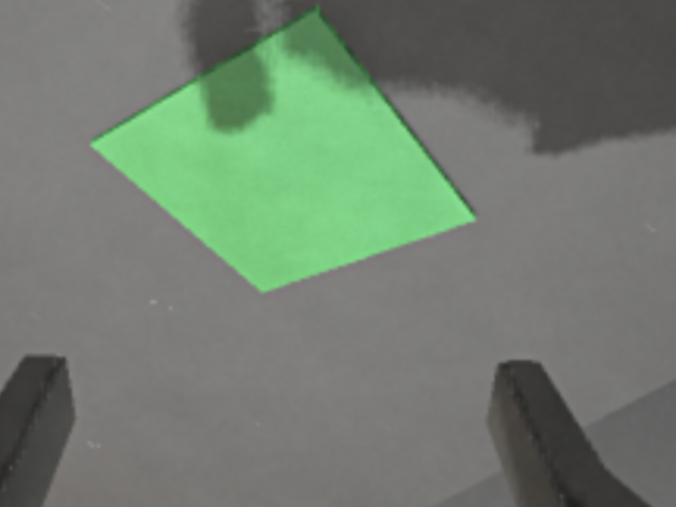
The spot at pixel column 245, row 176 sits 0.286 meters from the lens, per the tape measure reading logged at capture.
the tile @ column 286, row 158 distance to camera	0.276 meters.
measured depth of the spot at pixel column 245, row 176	0.286 meters.
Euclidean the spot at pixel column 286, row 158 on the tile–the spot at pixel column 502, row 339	0.165 meters.
